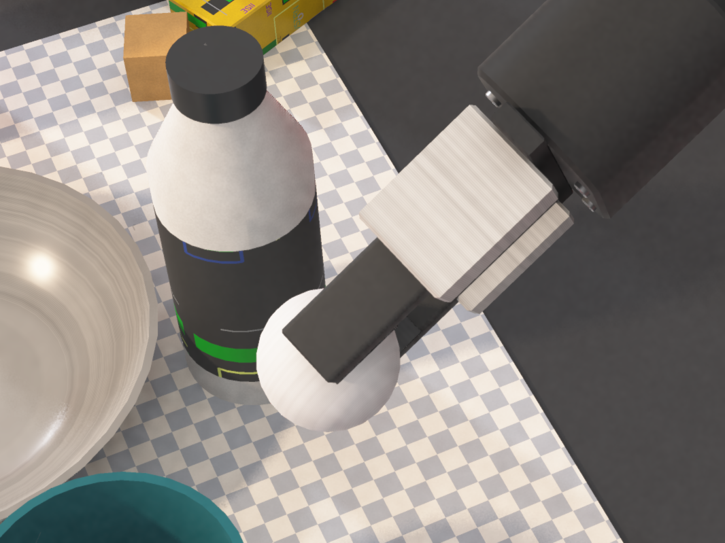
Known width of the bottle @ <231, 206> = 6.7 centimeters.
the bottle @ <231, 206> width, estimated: 6.7 centimeters.
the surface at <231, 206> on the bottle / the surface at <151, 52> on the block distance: 23.2 centimeters.
